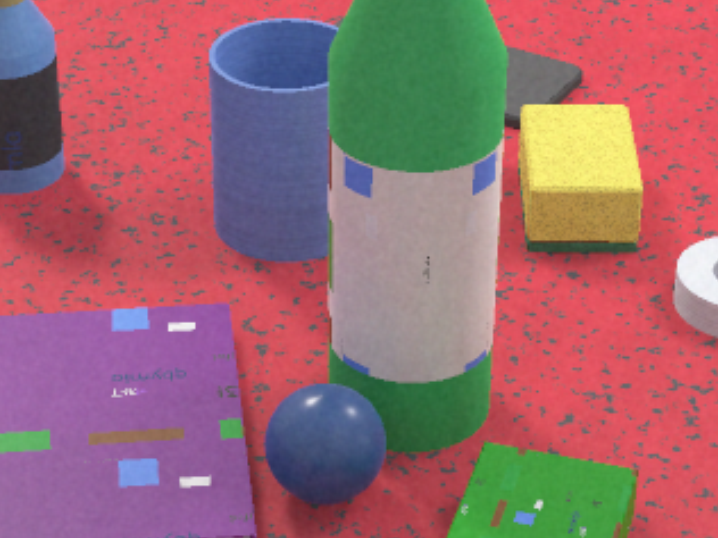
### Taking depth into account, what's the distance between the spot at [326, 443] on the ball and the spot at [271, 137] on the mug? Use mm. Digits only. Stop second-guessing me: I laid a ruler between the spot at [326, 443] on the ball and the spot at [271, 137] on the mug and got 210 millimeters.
210

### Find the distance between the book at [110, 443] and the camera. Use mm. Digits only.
993

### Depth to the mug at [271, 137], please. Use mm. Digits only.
1106

